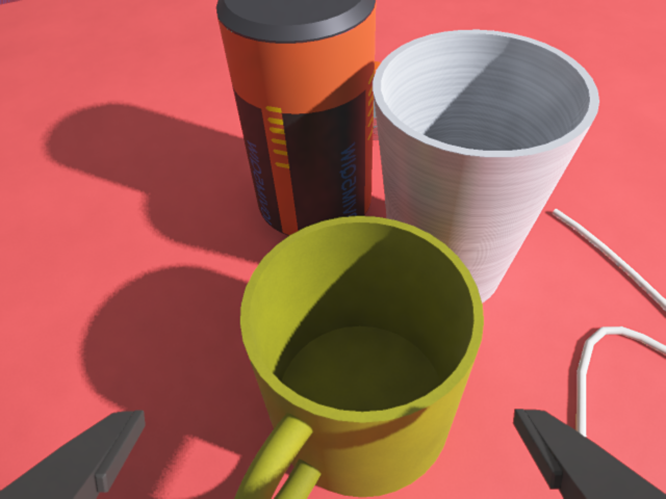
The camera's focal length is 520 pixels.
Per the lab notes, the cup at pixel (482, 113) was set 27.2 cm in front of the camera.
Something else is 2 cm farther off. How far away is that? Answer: 29.2 cm
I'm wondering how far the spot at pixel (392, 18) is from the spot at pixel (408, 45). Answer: Around 29.8 cm
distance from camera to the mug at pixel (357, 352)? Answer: Around 27.5 cm
